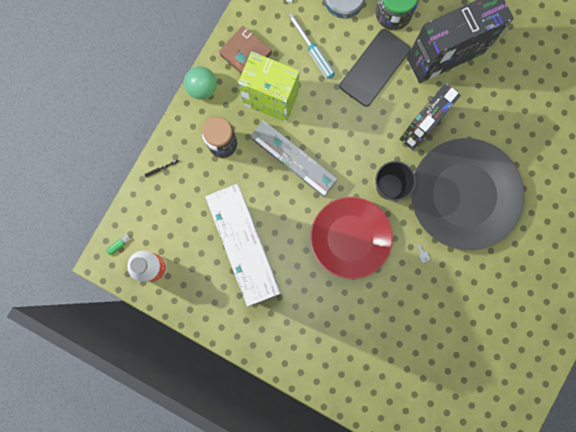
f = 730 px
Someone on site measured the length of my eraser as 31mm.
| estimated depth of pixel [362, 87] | 1504mm |
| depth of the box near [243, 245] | 1168mm |
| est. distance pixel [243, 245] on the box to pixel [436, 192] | 500mm |
